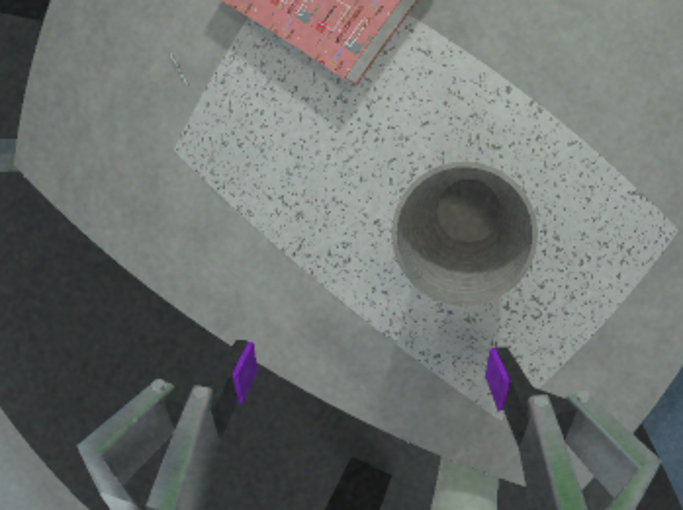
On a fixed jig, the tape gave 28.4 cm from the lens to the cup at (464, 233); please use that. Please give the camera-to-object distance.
28.4 cm
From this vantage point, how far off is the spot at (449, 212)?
28.4 cm
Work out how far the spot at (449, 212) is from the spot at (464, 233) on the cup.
2 cm
